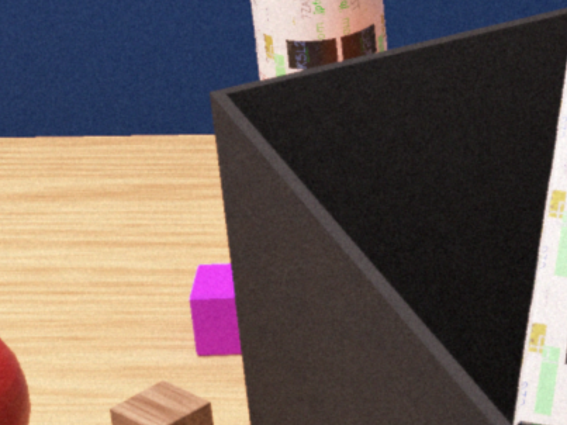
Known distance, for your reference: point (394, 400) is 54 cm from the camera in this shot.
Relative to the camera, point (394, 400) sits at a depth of 54 cm.
